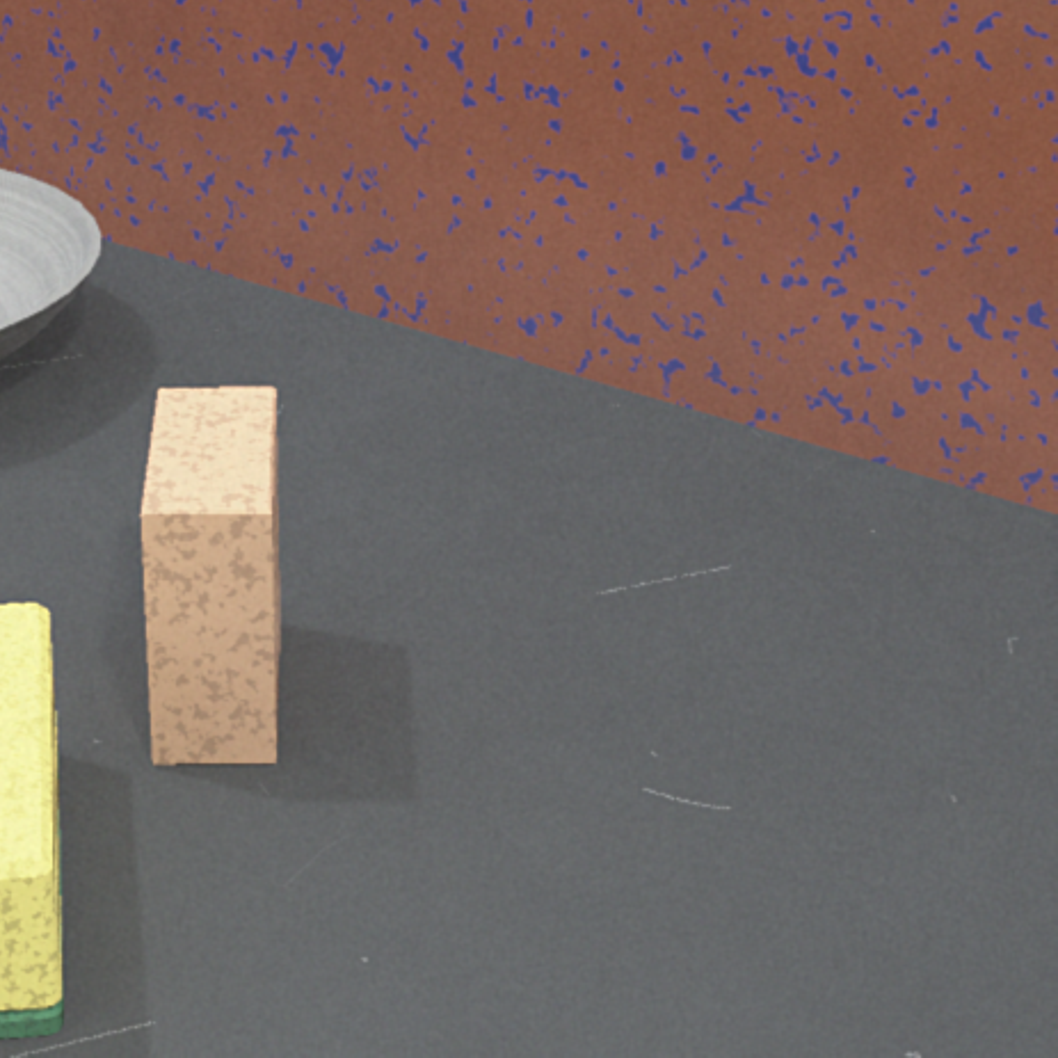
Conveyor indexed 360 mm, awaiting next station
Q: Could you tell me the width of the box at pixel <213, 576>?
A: 29 mm, roughly.
